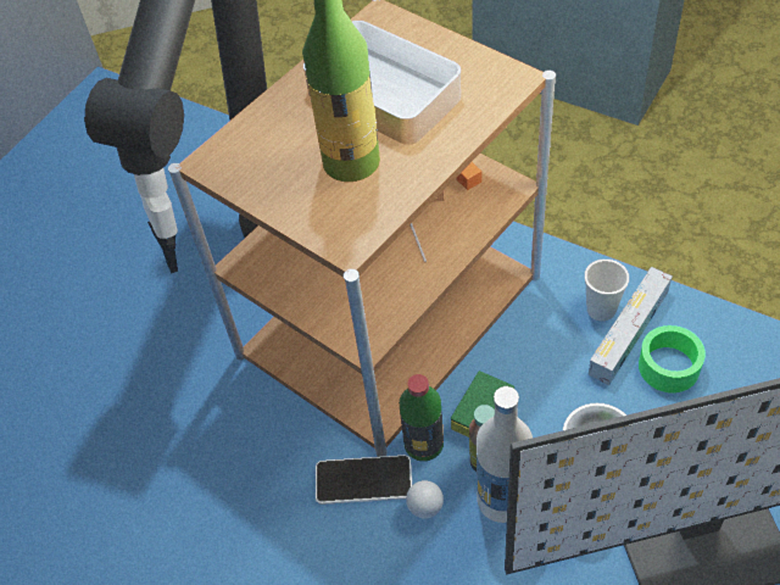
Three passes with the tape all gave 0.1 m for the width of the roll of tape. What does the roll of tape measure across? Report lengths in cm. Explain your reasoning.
Physical span ≈ 10.0 cm, as given
So the width is 10.0 cm.
